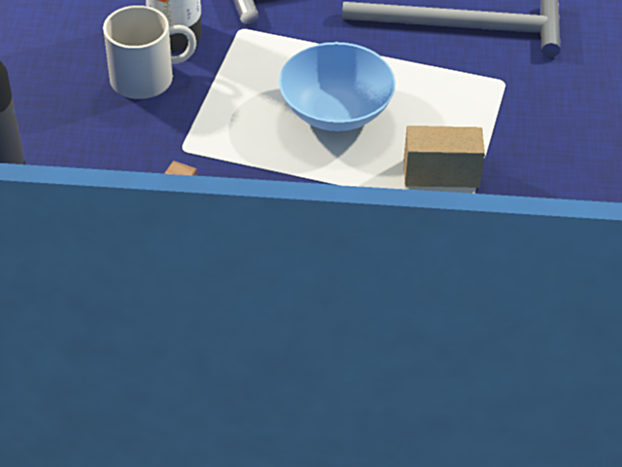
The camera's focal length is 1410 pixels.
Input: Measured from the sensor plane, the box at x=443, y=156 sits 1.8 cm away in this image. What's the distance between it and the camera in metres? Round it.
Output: Roughly 1.8 meters. The 1.8 cm figure must have the wrong number or unit.
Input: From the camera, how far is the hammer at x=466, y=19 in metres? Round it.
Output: ~2 meters
